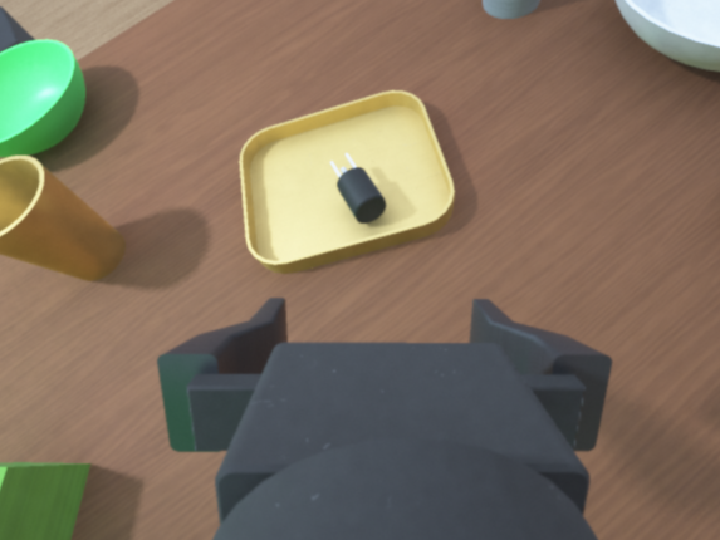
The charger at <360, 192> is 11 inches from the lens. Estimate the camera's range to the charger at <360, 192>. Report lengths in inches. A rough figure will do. 11 inches.
